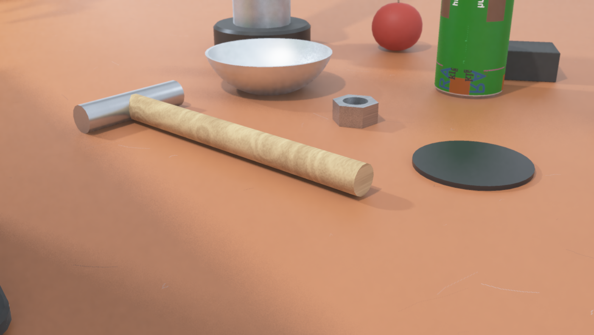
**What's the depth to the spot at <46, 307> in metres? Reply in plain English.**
The spot at <46, 307> sits about 0.341 m away.

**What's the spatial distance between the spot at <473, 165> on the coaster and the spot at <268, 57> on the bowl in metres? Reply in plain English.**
The distance is about 0.342 m.

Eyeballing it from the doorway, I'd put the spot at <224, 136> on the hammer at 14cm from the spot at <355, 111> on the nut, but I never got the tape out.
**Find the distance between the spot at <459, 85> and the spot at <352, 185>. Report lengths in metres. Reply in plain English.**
The distance is about 0.284 m.

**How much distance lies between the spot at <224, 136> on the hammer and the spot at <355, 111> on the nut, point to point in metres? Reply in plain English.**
I'd say 0.134 m.

